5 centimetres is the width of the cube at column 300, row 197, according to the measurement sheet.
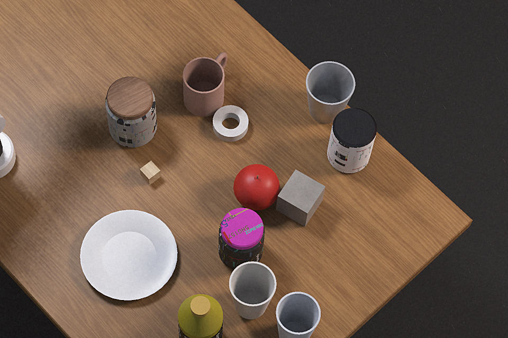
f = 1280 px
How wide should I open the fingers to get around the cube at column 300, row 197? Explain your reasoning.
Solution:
Actual size = 5.0 cm (from the question)
Answer: 5.0 cm
